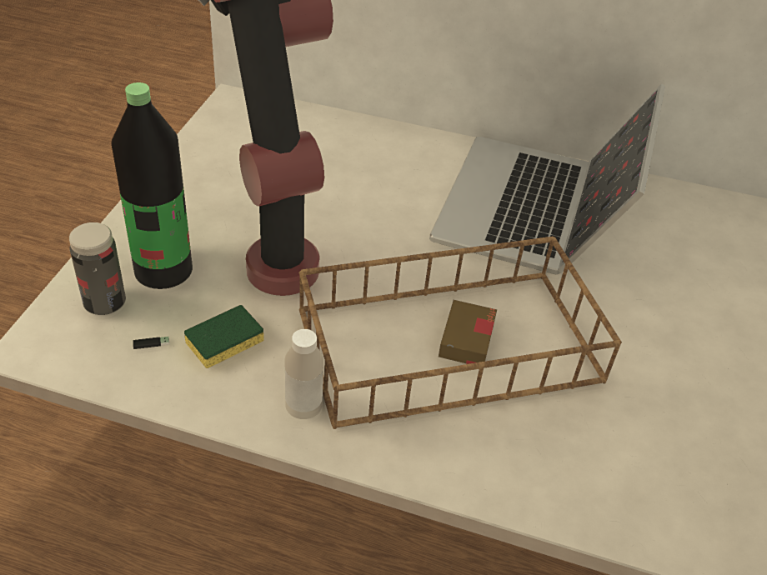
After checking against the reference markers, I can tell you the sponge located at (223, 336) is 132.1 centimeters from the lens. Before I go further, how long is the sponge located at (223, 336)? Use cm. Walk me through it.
Distance from the camera ≈ 132.1 cm (from the question)
Edge pixels: (192, 351), (255, 320)
Span in the image = √((255 − 192)² + (351 − 320)²) = 70 px
Focal length ≈ 860 px
True span = distance from the camera × span in the image ÷ focal length = 132.1 × 70 ÷ 860 = 10.8 cm
